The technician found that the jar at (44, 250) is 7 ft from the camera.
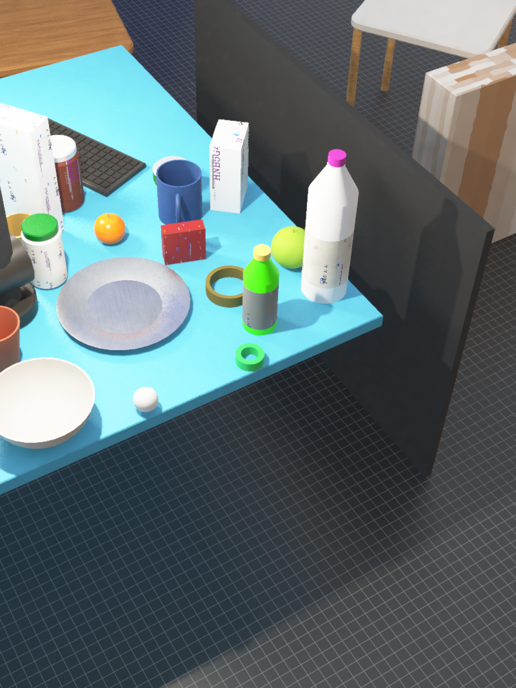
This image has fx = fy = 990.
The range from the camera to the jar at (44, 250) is 7 ft.
